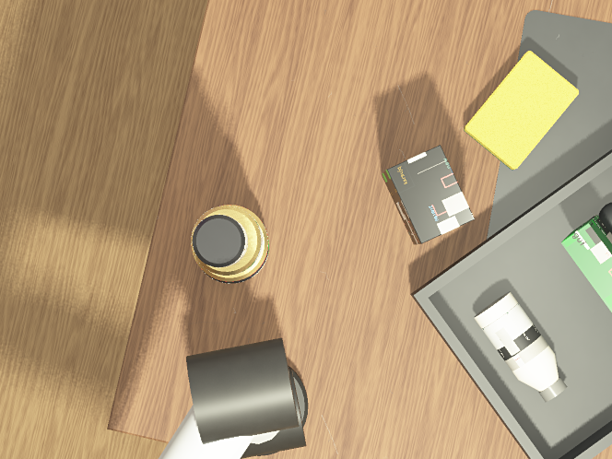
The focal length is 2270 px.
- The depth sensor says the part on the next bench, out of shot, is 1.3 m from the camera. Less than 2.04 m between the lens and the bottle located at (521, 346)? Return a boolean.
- False
